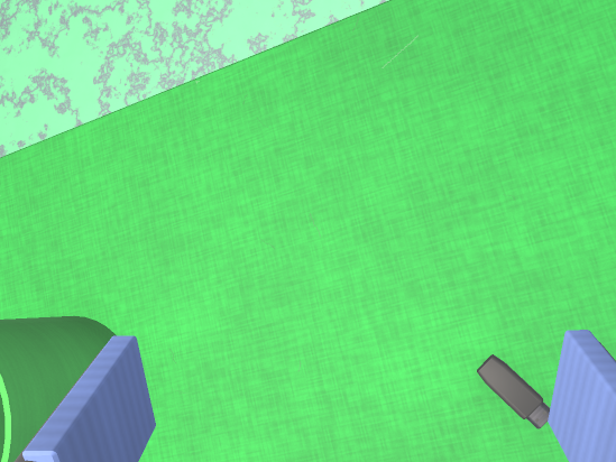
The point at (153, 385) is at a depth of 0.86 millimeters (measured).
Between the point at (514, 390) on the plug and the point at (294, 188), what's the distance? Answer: 143 millimeters or so.
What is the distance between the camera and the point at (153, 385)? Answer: Roughly 268 millimeters. The 0.86 millimeters figure must have the wrong number or unit.
